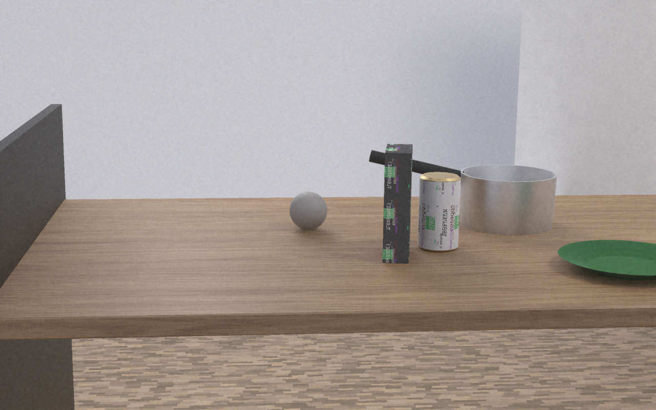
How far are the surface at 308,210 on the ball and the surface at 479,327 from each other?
roughly 0.49 metres

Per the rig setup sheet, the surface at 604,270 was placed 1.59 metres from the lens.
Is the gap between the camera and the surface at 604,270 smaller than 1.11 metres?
no

